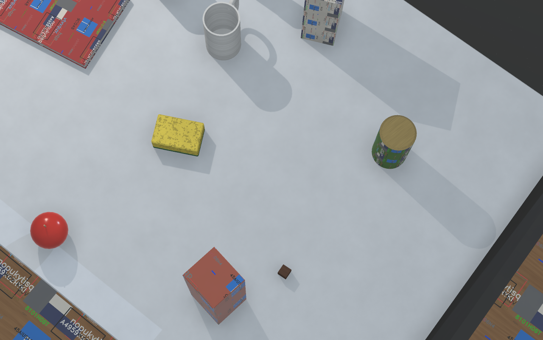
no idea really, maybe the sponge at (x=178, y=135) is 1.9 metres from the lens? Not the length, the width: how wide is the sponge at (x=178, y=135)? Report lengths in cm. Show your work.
Distance ≈ 168.9 cm
Opposite edges: (174, 151), (181, 118)
Size in pixels = √((181 - 174)² + (151 - 118)²) = 34 px
Focal length ≈ 910 px
Physical size = distance × size in pixels / focal length = 168.9 × 34 / 910 = 6.3 cm
